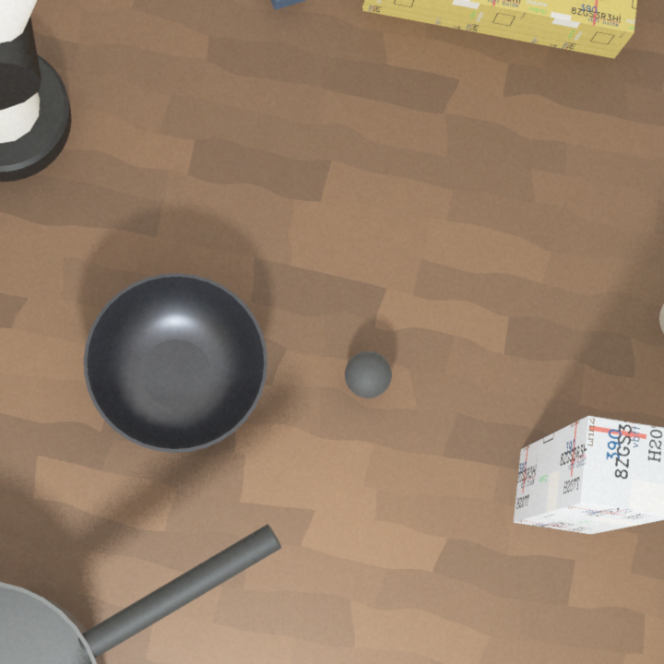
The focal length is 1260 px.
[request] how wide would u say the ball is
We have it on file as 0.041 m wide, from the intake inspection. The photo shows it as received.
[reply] 0.041 m.
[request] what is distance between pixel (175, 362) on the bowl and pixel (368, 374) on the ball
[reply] About 0.175 m.
